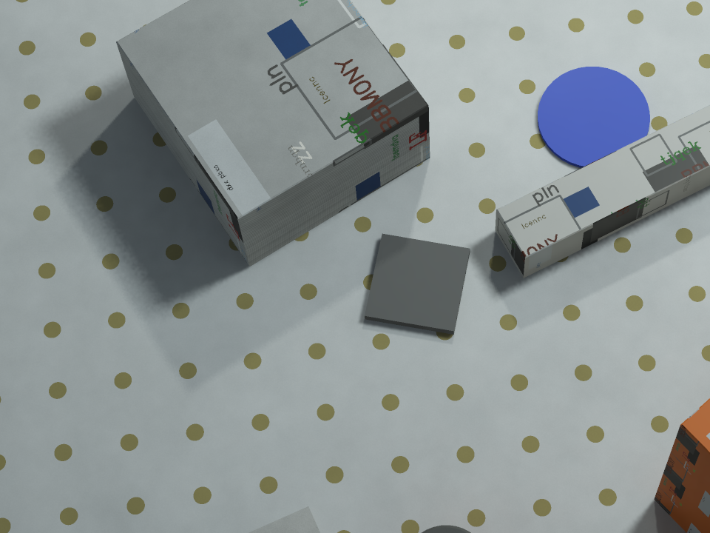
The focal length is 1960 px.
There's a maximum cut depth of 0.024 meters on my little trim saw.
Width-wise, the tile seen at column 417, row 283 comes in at 0.07 meters.
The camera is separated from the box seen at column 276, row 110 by 1.41 meters.
